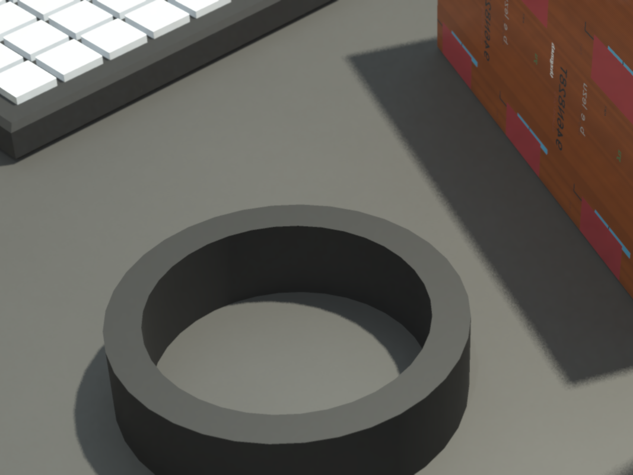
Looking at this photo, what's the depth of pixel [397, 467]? 40.5 cm
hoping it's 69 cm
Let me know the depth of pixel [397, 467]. 40.5 cm
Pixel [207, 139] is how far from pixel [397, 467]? 16.8 cm
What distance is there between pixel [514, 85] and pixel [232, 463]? 17.6 cm
